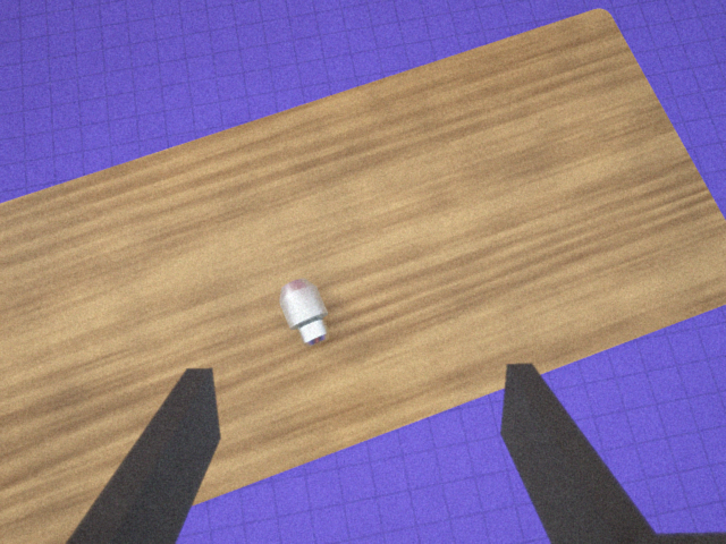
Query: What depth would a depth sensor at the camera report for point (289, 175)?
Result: 30.9 centimeters
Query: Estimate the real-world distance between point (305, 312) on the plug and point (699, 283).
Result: 24.3 centimeters
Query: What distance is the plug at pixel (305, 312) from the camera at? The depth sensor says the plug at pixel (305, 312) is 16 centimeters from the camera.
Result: 16 centimeters
